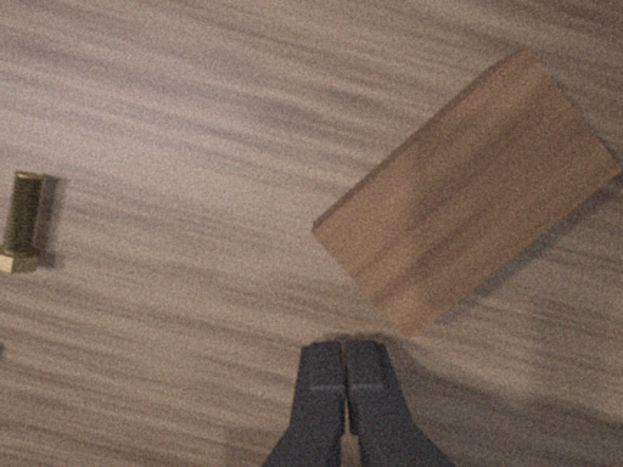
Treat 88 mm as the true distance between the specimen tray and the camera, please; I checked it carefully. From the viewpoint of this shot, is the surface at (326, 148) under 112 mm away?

Yes

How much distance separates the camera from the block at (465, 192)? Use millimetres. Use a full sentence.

The block at (465, 192) sits 80 mm from the camera.

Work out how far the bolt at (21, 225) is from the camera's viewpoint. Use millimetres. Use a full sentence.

The bolt at (21, 225) is at a depth of 94 mm.

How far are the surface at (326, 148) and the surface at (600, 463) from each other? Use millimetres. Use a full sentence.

Measured in 3D, the distance from the surface at (326, 148) to the surface at (600, 463) is 110 mm.

